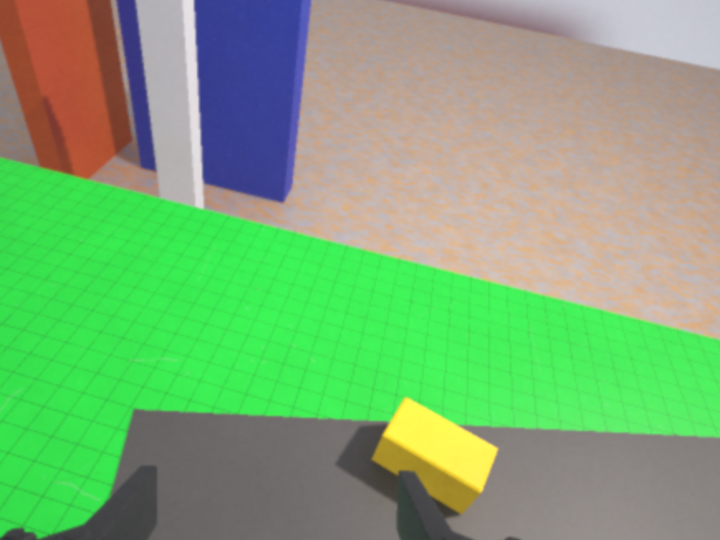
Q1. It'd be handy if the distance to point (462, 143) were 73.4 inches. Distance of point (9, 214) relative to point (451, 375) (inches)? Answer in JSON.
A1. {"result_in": 17.1}

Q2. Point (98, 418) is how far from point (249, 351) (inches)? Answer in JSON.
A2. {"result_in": 4.6}

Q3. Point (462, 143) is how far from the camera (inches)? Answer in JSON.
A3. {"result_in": 96.2}

